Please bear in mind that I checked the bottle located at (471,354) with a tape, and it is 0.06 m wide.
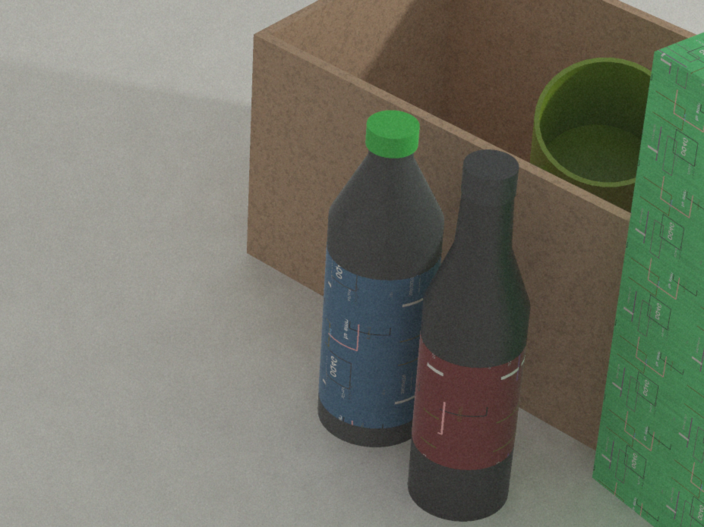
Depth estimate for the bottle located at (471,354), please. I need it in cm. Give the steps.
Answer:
Physical span: about 6.0 cm (as stated)
Endpoints: (420, 329), (526, 341)
Span in pixels = sqrt((526 - 420)^2 + (341 - 329)^2) = 107 px
Focal length: about 2440 px
Distance from the camera = focal length * physical span / span in pixels = 2440 * 6.0 / 107 = 136.8 cm
